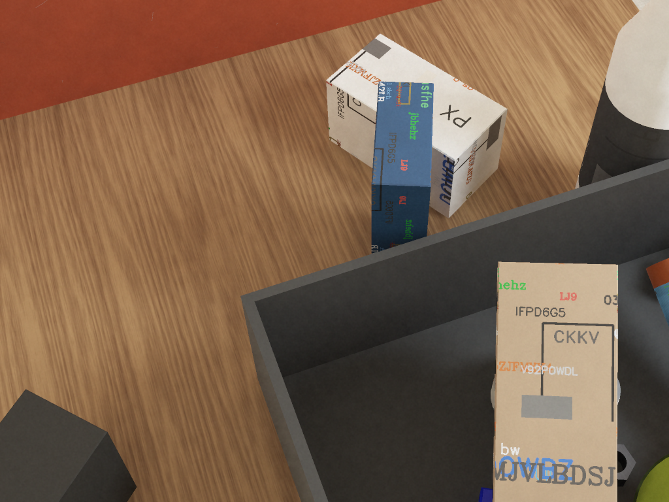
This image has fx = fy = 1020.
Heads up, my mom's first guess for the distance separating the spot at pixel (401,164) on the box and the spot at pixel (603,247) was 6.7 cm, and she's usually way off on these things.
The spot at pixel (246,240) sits 83 cm from the camera.
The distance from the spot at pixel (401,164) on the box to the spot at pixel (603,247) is 20.5 cm.
